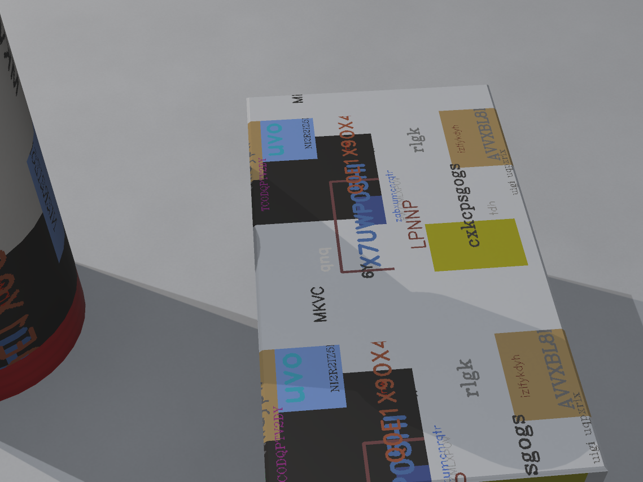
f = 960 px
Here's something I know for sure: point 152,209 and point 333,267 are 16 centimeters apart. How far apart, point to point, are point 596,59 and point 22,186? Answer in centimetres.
30.3cm.

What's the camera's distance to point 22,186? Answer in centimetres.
30.4cm.

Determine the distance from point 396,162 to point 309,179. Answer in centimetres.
2.8cm.

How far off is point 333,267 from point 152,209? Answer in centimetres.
16cm.

